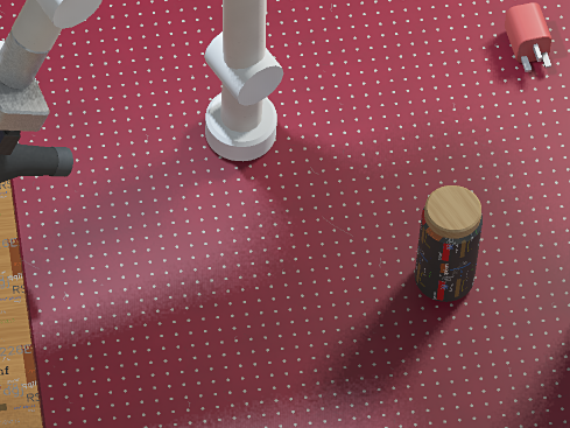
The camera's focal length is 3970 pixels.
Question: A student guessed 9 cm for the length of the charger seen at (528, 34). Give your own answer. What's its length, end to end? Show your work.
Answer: Depth ≈ 424.8 cm
Opposite edges: (518, 5), (537, 61)
Size in pixels = √((537 - 518)² + (61 - 5)²) = 59 px
True size = depth · size in pixels / focal length = 424.8 · 59 / 3970 = 6.3 cm
